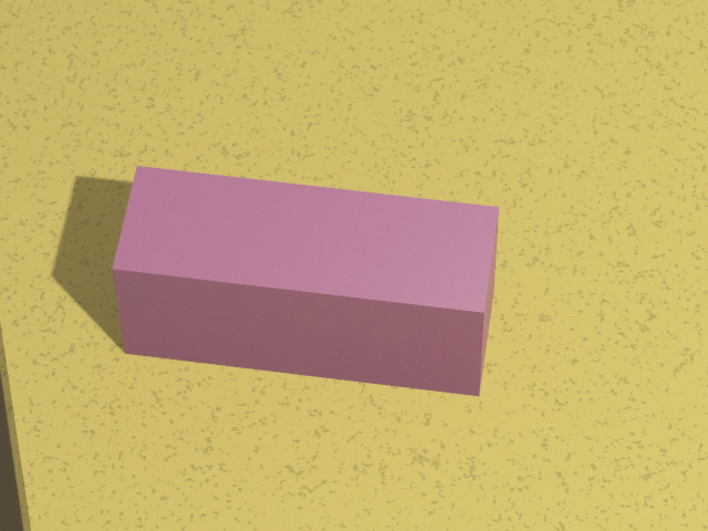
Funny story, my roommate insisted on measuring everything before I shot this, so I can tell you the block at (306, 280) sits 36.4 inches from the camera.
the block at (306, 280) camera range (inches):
36.4
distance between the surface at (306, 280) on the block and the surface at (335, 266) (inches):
0.5
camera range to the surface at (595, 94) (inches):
41
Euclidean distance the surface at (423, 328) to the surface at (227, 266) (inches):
2.9
